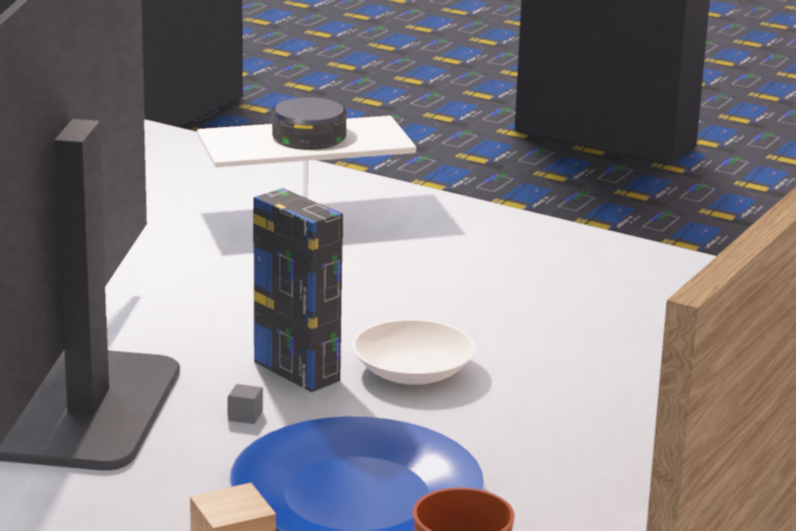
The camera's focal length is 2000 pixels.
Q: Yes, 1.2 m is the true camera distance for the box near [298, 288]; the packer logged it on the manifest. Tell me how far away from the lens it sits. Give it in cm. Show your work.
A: Distance from the camera = 120.0 cm (as stated)
Answer: 120.0 cm
